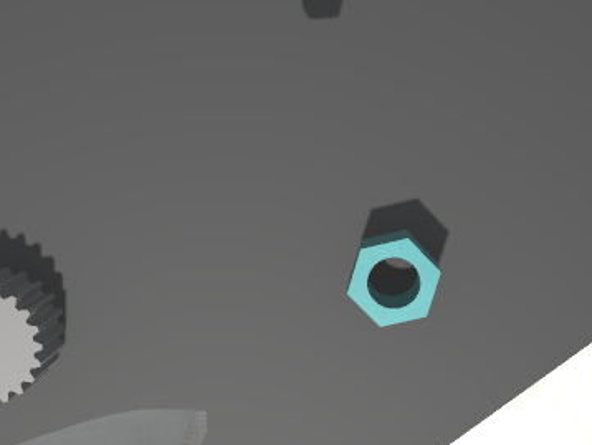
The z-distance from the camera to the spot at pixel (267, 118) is 8.7 inches.
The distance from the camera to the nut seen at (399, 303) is 8.6 inches.
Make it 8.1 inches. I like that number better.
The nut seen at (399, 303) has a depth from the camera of 8.6 inches.
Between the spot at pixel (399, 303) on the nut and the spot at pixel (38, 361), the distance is 4.5 inches.
